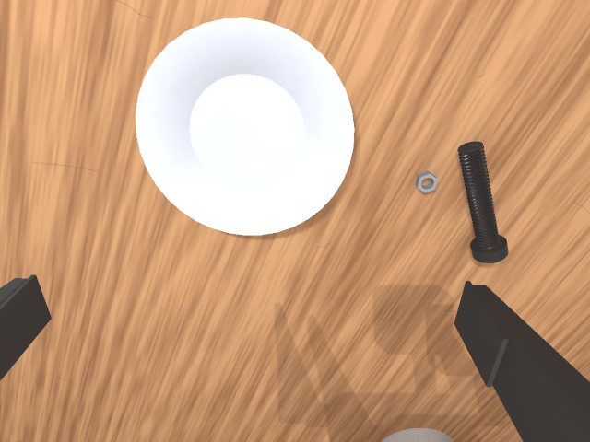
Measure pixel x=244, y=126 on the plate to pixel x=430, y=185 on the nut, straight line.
5.4 inches
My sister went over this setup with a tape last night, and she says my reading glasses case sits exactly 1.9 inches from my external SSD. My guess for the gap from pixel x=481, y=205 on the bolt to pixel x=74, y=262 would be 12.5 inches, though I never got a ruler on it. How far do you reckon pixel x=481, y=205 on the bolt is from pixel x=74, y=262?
12.4 inches
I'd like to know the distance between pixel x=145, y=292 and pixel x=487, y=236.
10.8 inches
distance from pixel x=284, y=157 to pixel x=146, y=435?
13.5 inches
